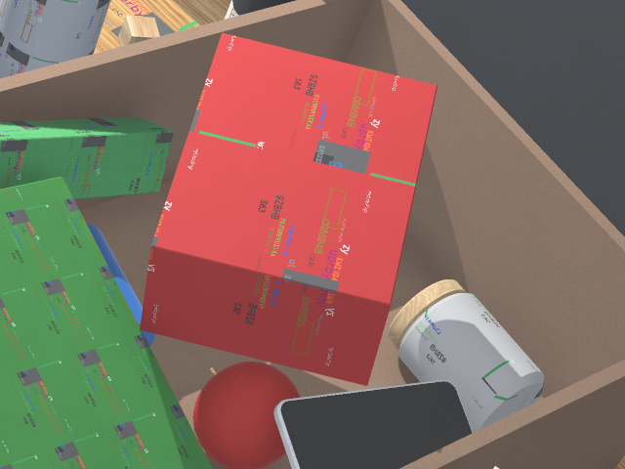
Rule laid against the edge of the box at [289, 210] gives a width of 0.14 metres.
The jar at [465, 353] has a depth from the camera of 1.29 metres.
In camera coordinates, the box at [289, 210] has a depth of 1.13 metres.
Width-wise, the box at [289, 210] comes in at 0.14 metres.
